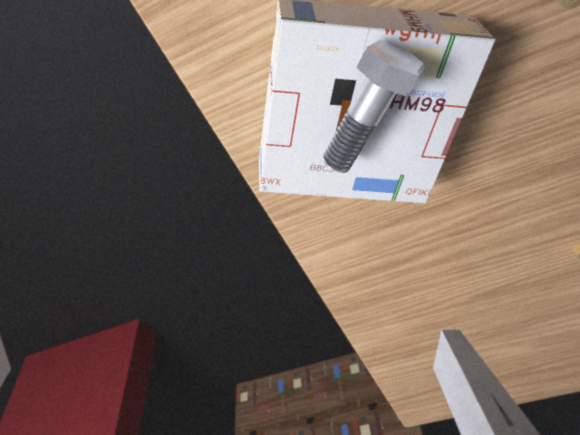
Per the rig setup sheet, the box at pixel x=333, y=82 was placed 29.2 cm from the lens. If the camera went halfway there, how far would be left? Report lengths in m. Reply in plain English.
That comes to 0.146 m.

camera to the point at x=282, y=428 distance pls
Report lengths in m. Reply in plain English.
1.659 m from the camera.

